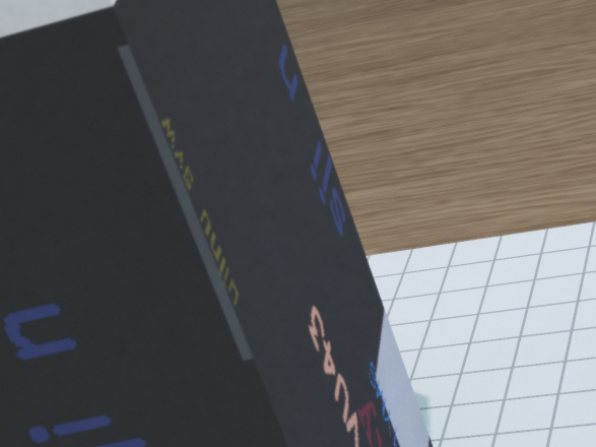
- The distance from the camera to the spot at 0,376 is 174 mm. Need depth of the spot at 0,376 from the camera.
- Depth: 174 mm.
